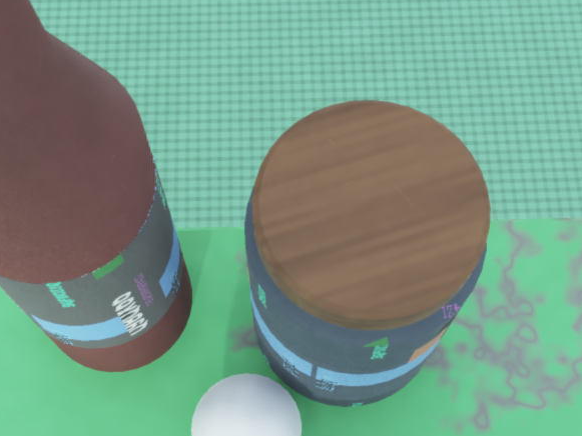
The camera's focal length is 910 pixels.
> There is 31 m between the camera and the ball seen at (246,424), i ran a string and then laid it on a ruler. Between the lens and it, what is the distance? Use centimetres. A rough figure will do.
It looks closer to 31 cm, so I'd double-check that 31 m.
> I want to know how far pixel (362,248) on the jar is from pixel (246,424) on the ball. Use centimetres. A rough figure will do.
10 cm
